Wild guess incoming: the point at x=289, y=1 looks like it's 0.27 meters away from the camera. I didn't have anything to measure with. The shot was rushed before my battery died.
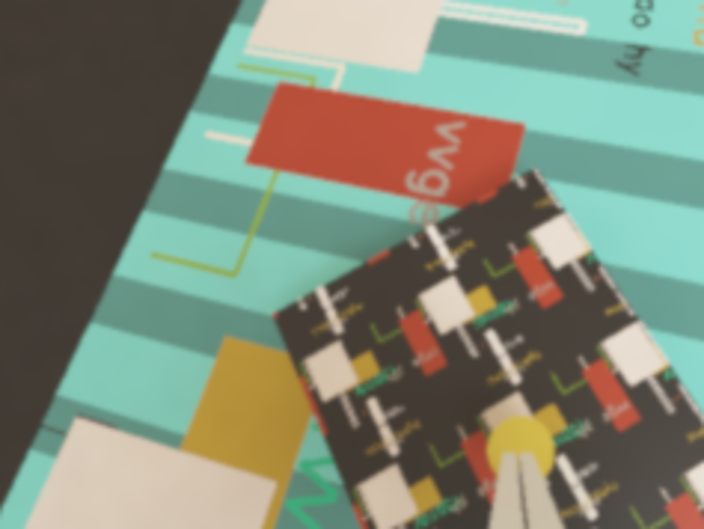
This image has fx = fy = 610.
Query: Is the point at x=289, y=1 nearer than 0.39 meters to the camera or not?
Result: Yes
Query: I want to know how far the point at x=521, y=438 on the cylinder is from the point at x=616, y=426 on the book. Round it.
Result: Roughly 0.04 meters
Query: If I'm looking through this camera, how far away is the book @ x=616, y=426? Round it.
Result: Roughly 0.2 meters
